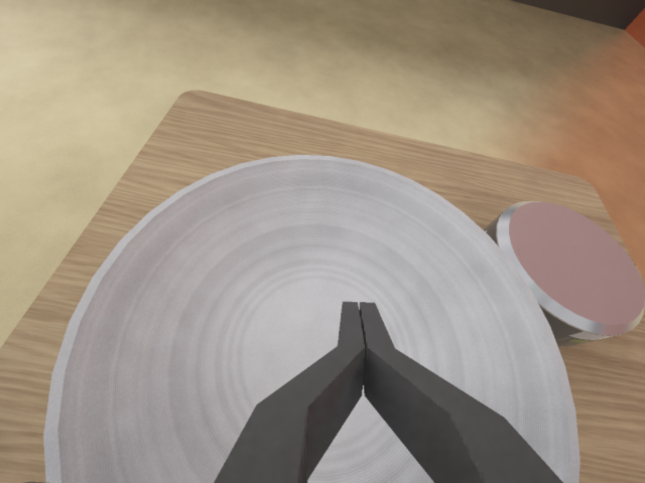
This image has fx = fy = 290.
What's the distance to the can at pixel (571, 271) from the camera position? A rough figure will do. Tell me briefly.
About 15 cm.
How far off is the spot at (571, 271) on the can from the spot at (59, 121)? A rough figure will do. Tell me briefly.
approx 33 cm
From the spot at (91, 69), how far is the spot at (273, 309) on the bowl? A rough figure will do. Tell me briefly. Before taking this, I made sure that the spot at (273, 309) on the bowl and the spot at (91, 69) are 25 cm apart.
25 cm, as you mentioned.
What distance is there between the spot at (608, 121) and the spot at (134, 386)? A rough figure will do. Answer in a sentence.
It comes to 50 cm.
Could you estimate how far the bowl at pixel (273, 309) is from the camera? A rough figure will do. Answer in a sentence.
That's 15 cm.
